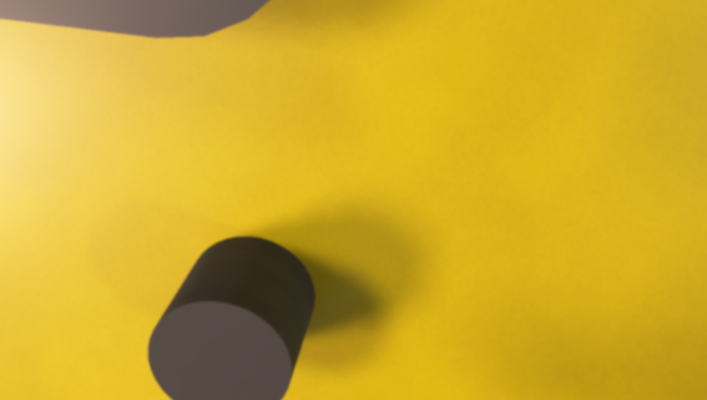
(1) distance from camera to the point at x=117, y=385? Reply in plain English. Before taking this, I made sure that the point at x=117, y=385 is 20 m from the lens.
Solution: I think there's been a mix-up: it looks like 19.5 centimetres, not 20 m.
